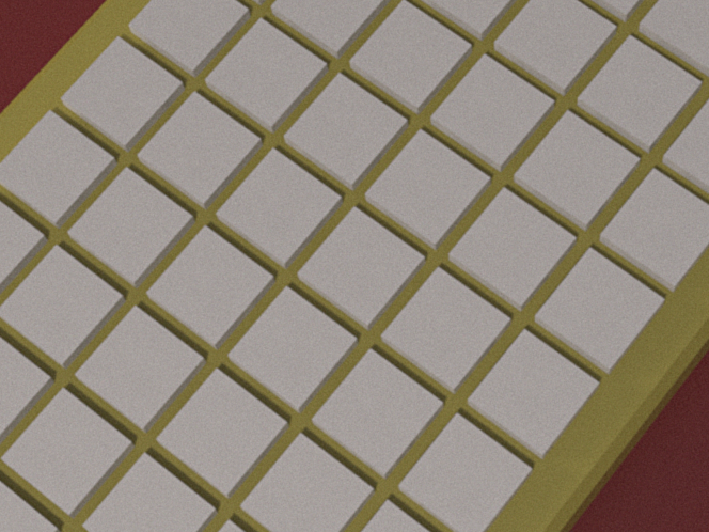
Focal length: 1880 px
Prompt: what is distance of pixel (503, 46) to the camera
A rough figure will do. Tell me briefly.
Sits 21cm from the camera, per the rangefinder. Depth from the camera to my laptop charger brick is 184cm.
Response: The camera is 21cm from pixel (503, 46).

